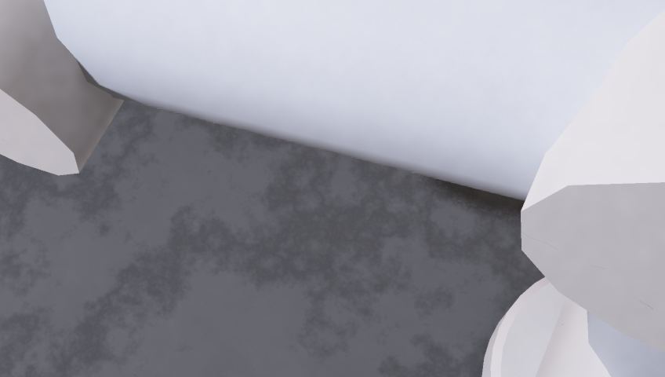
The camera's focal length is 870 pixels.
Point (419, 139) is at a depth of 18 cm.
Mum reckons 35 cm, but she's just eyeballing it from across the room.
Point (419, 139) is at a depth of 18 cm.
